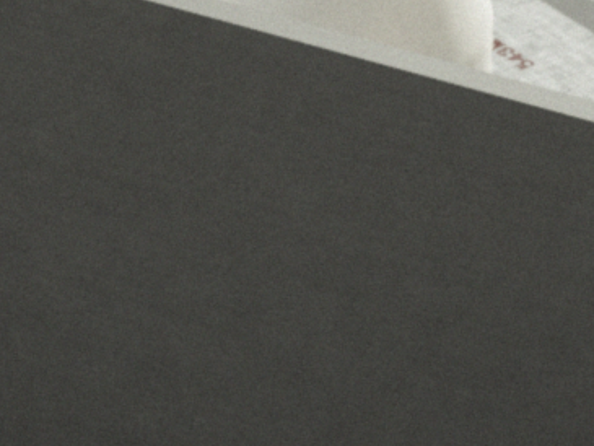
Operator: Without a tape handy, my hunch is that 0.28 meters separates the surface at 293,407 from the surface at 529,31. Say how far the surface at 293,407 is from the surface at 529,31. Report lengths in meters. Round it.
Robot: about 1.67 meters
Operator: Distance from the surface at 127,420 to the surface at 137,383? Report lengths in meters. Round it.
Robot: about 0.01 meters
